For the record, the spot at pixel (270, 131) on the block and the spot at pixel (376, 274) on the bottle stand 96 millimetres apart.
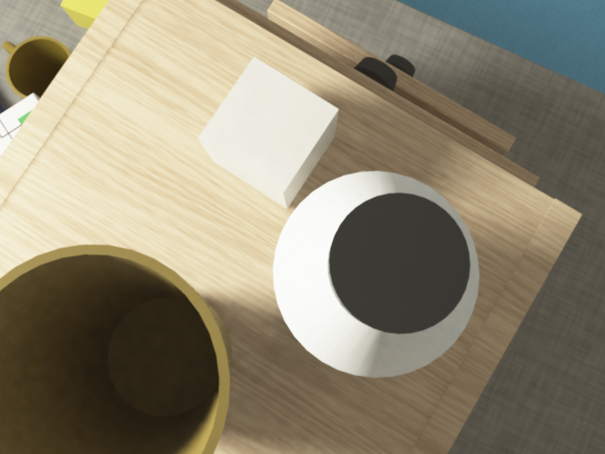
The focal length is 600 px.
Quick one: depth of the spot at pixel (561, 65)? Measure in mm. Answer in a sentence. The depth of the spot at pixel (561, 65) is 1158 millimetres.
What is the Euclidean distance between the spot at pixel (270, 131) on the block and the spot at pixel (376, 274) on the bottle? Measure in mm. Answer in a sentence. The straight-line distance between the spot at pixel (270, 131) on the block and the spot at pixel (376, 274) on the bottle is 96 millimetres.
